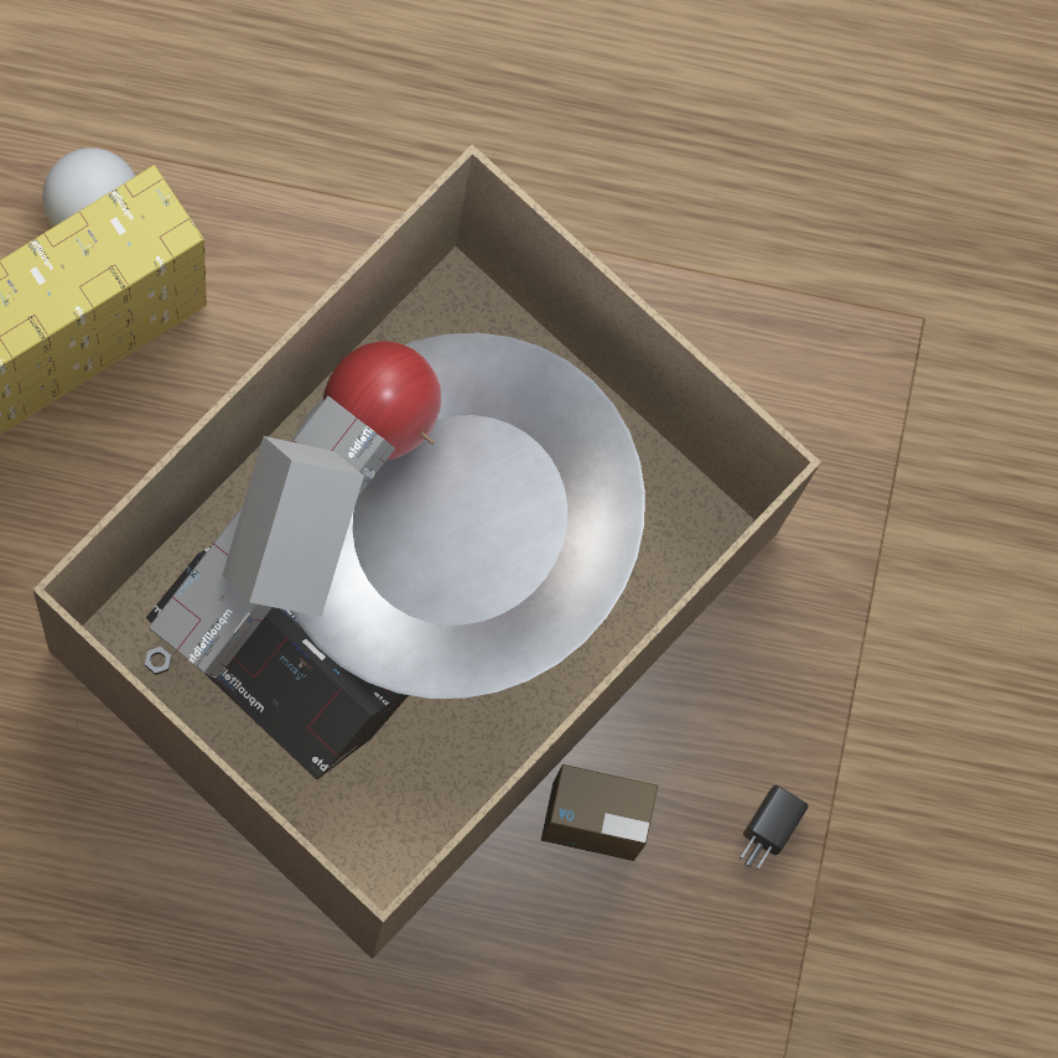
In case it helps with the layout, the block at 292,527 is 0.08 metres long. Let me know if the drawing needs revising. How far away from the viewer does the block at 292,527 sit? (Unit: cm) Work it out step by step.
Physical size ≈ 8.0 cm (as stated)
Endpoints: (269, 606), (316, 447)
Size in pixels = √((316 - 269)² + (606 - 447)²) = 166 px
Focal length ≈ 4160 px
Distance from the camera = focal length · physical size / size in pixels = 4160 · 8.0 / 166 = 200.5 cm
